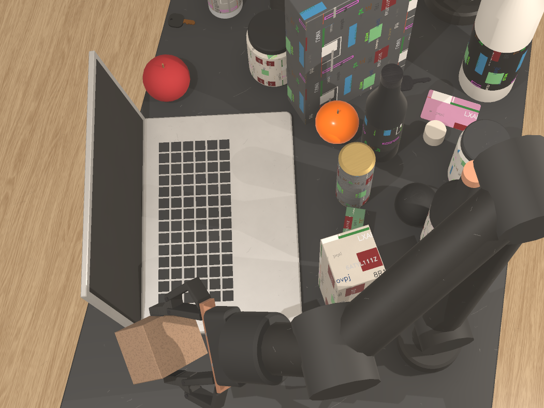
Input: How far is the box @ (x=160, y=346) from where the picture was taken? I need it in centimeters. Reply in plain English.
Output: The camera sees the box @ (x=160, y=346) at a depth of 103.4 centimetres.
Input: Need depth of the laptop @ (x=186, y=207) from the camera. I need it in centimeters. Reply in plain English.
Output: The depth of the laptop @ (x=186, y=207) is 147.3 centimetres.
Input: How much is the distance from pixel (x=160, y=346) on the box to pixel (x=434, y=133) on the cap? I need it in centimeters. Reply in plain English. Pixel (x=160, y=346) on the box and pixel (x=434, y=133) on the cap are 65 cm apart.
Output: The 3D distance between pixel (x=160, y=346) on the box and pixel (x=434, y=133) on the cap comes to 65 centimetres.
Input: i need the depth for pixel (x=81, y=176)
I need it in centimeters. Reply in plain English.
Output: The distance from the camera to pixel (x=81, y=176) is 237.5 centimetres.
